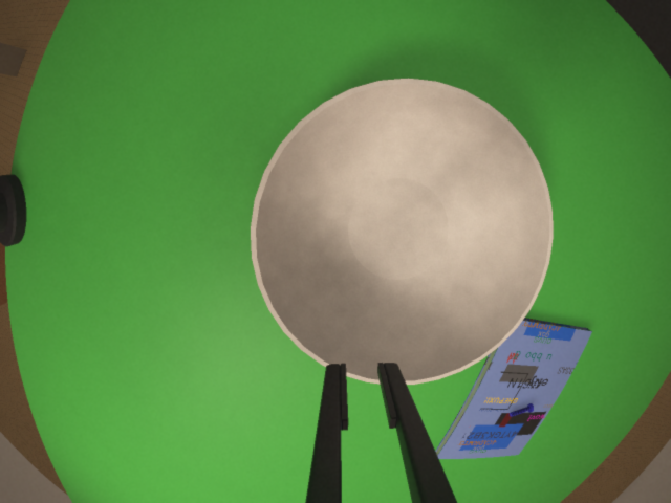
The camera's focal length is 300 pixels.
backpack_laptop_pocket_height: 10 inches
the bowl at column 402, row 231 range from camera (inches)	8.1
